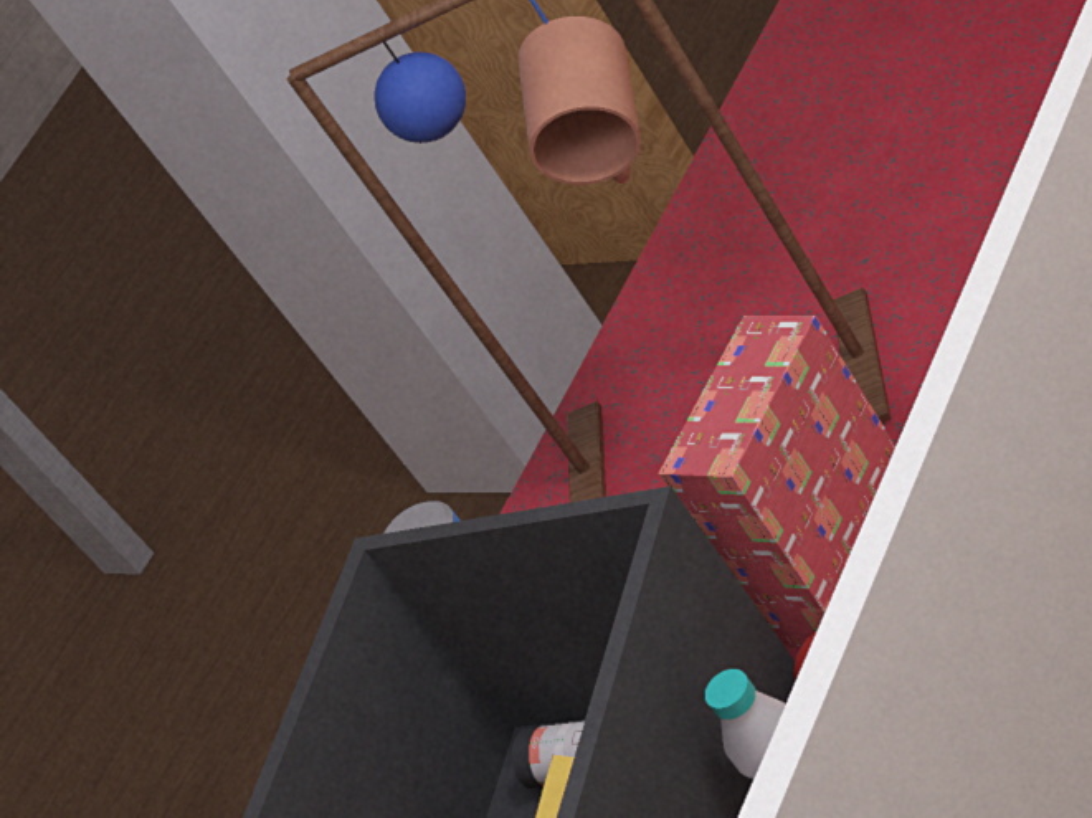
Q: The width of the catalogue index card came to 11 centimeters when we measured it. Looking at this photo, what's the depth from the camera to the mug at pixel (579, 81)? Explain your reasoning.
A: Actual size ≈ 7.7 cm
Opposite edges: (524, 108), (632, 95)
Size in pixels = √((632 − 524)² + (108 − 95)²) = 109 px
Focal length ≈ 2370 px
Depth = focal length × actual size ÷ size in pixels = 2370 × 7.7 ÷ 109 = 167.4 cm
